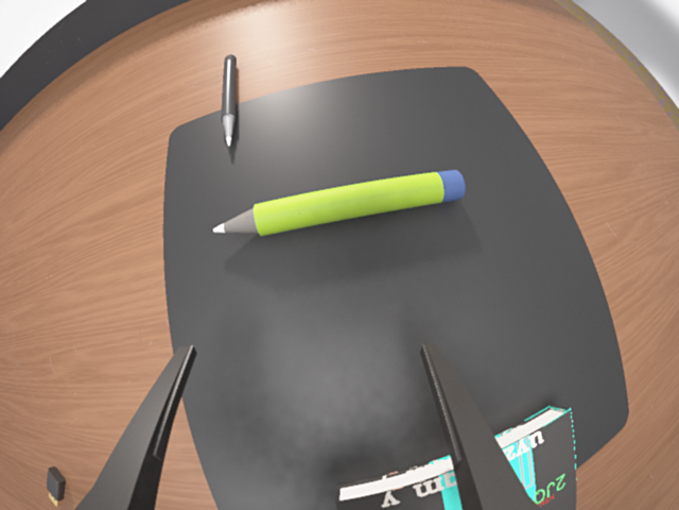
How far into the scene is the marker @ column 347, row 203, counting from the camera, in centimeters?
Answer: About 13.7 cm.
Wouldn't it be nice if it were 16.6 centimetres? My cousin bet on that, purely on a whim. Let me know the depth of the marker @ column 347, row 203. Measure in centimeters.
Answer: About 13.7 cm.
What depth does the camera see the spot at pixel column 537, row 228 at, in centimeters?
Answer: About 14.6 cm.
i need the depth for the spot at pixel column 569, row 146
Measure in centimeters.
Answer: About 17 cm.
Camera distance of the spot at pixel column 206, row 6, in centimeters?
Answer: About 28.2 cm.
